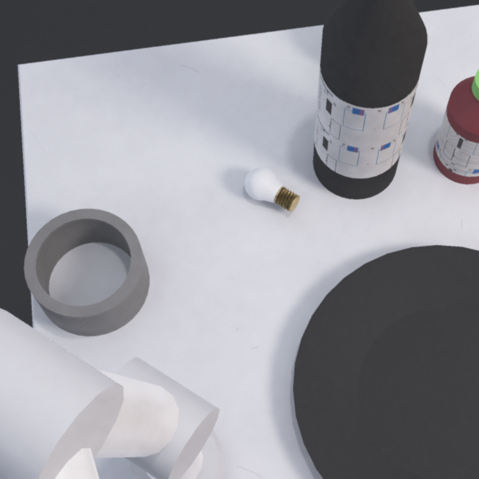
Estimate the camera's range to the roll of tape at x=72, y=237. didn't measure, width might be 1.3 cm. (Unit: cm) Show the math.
True span ≈ 9.1 cm
Opposite edges: (38, 302), (138, 242)
Span in pixels = √((138 - 38)² + (302 - 242)²) = 117 px
Focal length ≈ 930 px
Depth = focal length · true span / span in pixels = 930 · 9.1 / 117 = 72.3 cm
